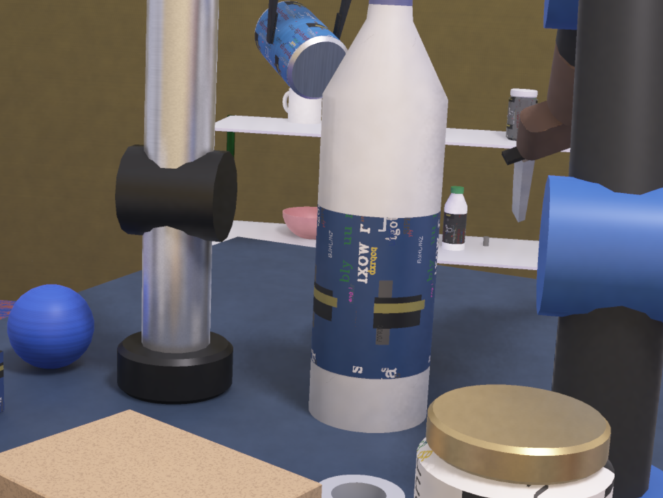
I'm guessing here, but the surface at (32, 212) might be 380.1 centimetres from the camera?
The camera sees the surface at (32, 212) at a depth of 369.1 centimetres.
